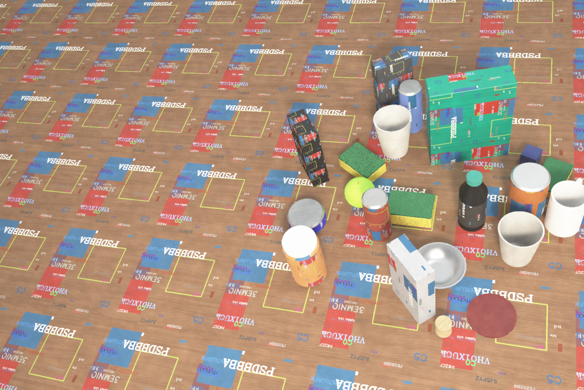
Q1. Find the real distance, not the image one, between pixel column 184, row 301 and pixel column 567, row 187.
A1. 32.3 inches

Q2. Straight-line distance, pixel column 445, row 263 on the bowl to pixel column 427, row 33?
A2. 28.8 inches

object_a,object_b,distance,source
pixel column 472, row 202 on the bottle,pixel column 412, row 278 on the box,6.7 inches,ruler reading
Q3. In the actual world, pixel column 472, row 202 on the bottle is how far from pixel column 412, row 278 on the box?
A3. 6.7 inches

